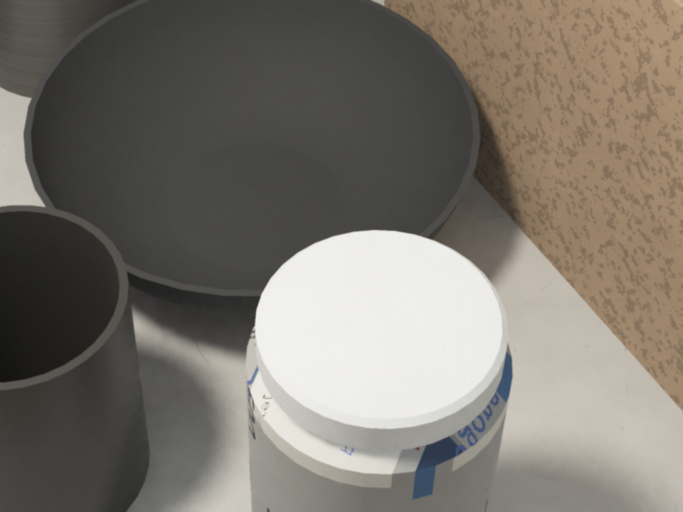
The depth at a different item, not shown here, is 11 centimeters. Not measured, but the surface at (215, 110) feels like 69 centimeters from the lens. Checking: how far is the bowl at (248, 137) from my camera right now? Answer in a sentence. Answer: The distance between the lens and the bowl at (248, 137) is 70.4 centimeters.
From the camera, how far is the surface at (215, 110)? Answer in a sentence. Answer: The range from the camera to the surface at (215, 110) is 70.8 centimeters.
